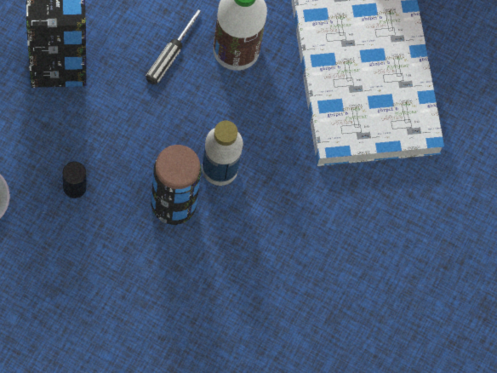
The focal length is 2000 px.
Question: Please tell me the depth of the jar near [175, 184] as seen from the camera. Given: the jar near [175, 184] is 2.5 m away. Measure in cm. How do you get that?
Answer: Depth = 250.0 cm (as stated)
Answer: 250.0 cm
